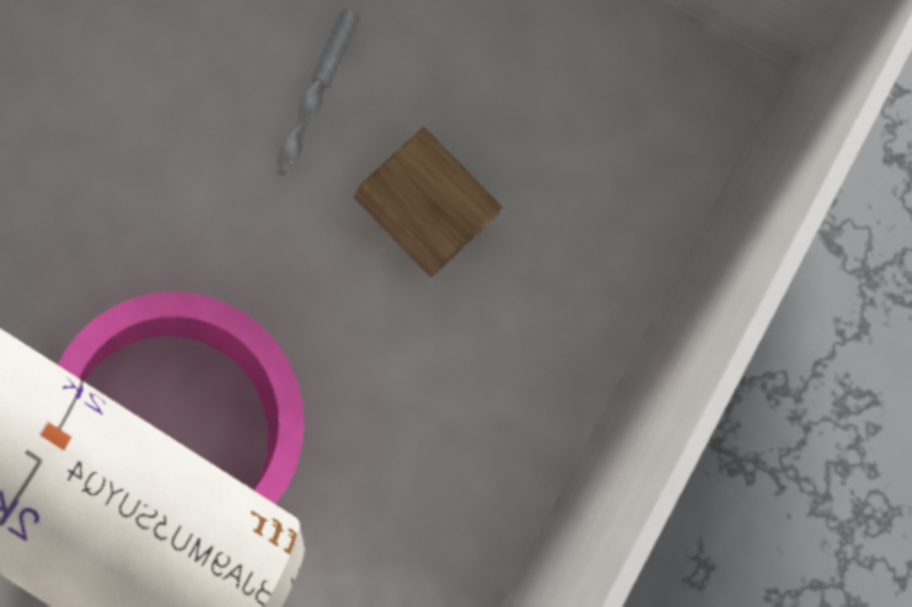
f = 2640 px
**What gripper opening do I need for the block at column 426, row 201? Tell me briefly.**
Just about 0.044 meters.

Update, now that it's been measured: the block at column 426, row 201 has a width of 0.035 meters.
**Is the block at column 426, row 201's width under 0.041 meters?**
yes

